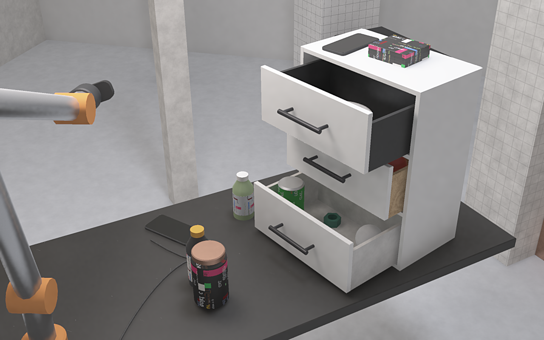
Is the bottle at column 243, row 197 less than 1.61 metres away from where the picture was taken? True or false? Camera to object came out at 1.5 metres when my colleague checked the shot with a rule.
True.
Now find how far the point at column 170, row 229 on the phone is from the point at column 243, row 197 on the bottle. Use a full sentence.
The 3D distance between the point at column 243, row 197 on the bottle and the point at column 170, row 229 on the phone comes to 0.19 metres.
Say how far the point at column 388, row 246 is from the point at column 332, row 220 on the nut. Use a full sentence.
The segment joining the point at column 332, row 220 on the nut and the point at column 388, row 246 has a length of 0.19 metres.
